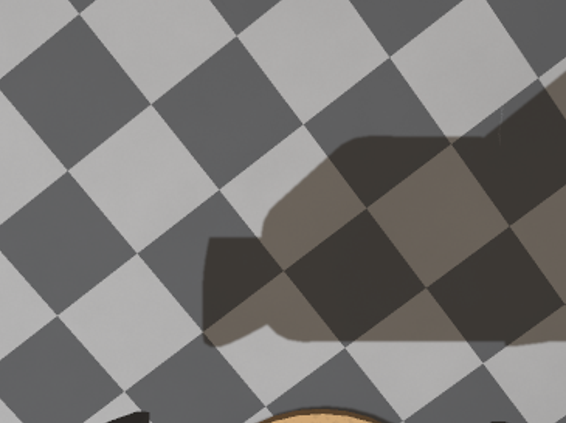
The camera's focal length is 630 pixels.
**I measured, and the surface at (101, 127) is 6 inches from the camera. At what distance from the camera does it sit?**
6 inches.

